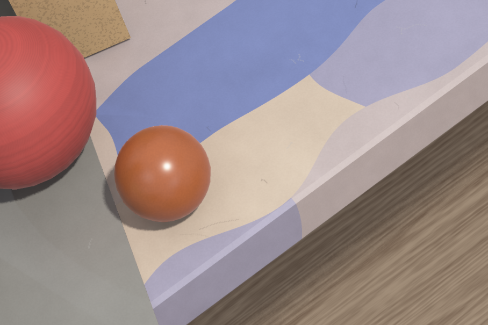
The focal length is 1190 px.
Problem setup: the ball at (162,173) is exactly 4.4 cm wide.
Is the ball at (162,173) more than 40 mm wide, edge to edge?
yes
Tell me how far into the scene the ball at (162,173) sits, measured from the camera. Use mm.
535
